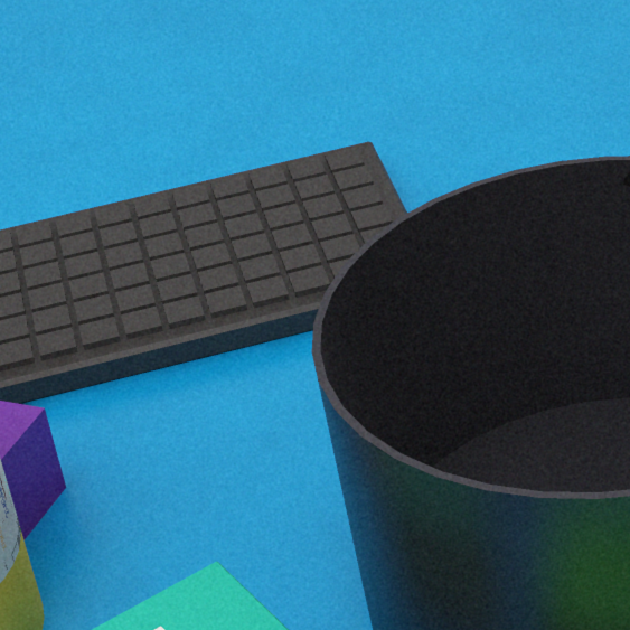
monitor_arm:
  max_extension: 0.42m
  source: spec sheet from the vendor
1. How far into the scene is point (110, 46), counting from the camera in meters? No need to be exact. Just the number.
1.2
